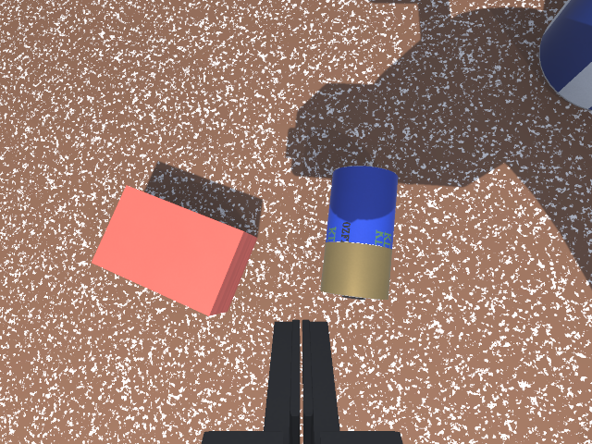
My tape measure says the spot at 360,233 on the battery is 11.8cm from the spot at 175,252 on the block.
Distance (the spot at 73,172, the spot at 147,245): 11.6cm
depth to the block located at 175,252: 23.2cm
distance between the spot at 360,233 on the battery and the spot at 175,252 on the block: 11.8cm
